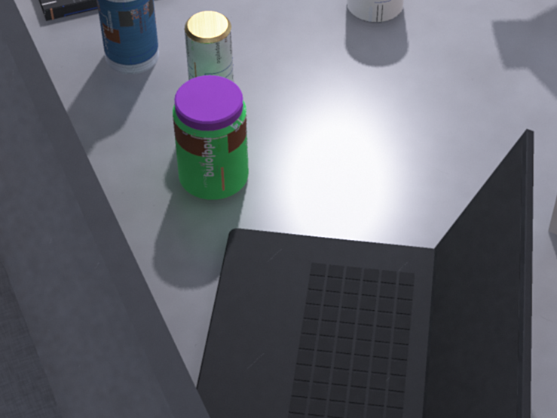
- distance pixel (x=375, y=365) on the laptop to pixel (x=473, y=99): 416 mm
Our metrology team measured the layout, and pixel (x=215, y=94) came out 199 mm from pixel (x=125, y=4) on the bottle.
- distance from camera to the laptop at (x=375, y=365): 1269 mm
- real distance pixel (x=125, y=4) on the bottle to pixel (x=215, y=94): 199 mm
